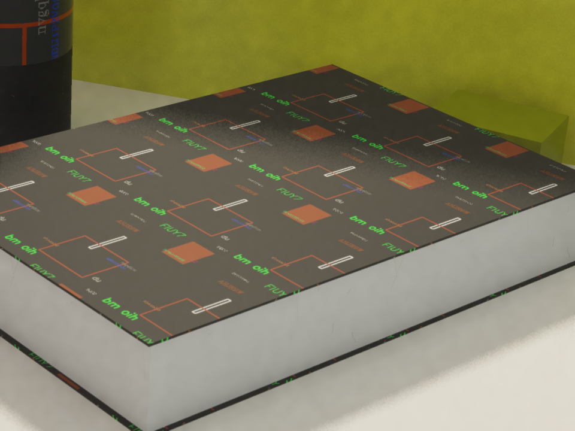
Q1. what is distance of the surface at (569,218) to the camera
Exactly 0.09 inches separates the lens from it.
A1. That 0.09 inches doesn't fit this picture. I'd estimate 24.8 inches.

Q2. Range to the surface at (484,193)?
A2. 24.2 inches.

